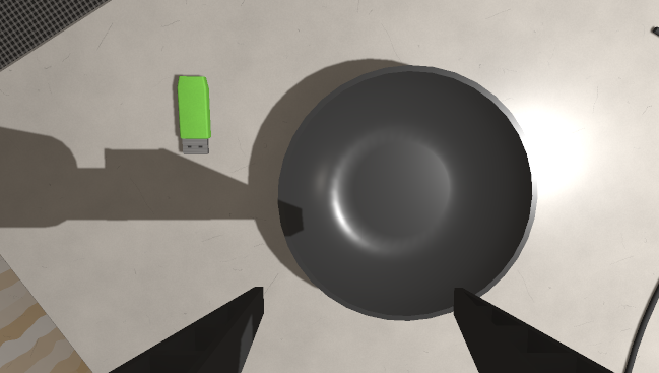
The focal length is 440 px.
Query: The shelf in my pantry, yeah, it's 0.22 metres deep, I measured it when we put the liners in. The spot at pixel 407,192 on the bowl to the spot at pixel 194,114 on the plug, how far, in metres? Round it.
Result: 0.13 metres.
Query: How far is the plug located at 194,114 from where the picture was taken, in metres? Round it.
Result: 0.25 metres.
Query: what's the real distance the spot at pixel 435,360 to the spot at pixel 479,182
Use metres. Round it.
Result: 0.12 metres.
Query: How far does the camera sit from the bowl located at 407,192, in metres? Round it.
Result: 0.26 metres.
